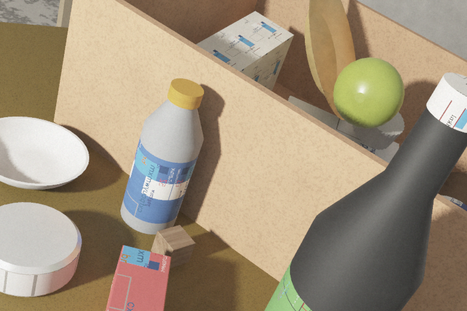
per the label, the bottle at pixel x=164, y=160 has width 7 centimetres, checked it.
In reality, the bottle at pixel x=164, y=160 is 7 centimetres wide.
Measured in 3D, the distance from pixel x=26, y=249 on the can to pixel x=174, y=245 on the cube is 17 centimetres.
